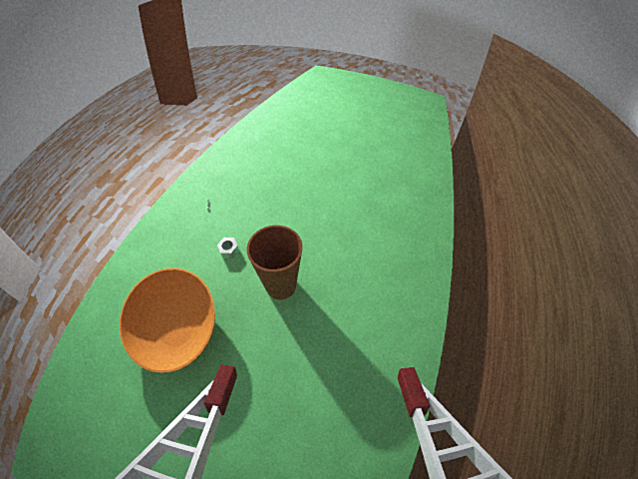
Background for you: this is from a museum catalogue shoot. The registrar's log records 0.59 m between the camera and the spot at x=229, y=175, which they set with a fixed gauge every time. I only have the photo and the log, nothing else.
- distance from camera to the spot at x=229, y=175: 0.59 m.
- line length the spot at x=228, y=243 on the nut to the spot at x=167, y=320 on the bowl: 0.18 m.
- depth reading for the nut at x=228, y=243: 0.47 m.
